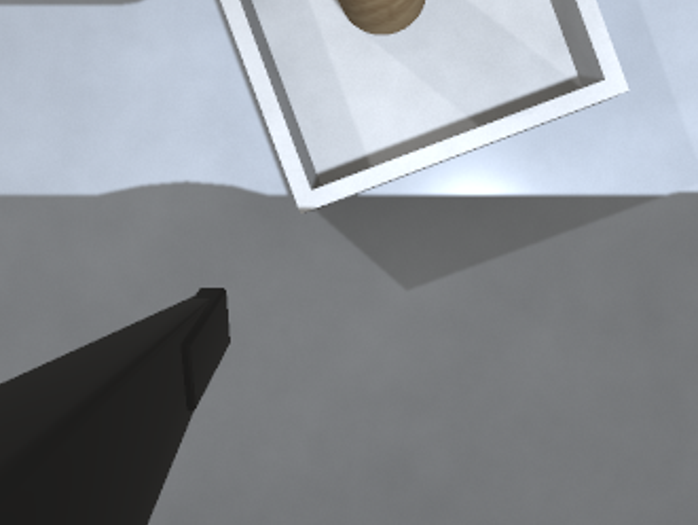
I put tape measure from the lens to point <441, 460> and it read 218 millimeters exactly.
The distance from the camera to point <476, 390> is 214 millimeters.
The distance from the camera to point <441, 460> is 218 millimeters.
